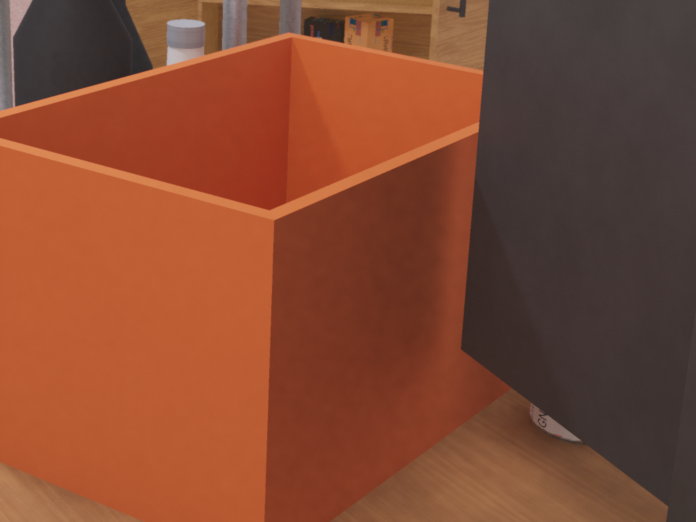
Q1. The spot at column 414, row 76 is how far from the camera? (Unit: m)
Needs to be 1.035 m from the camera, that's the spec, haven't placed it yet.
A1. 1.19 m.

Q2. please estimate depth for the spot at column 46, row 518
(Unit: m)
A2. 0.951 m.

